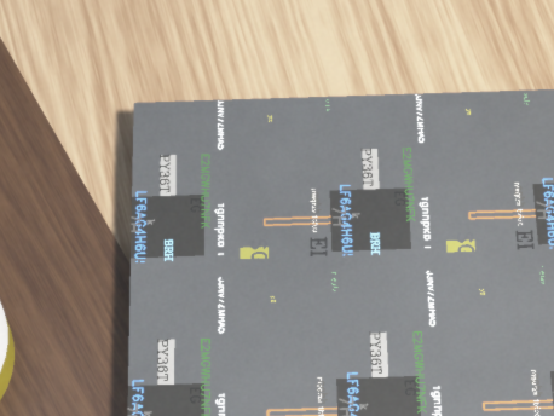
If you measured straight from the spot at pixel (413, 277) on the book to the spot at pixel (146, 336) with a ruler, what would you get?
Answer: roughly 9.5 centimetres
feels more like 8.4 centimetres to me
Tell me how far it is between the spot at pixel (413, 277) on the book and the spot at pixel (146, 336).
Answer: roughly 9.5 centimetres
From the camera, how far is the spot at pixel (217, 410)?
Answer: roughly 64.6 centimetres
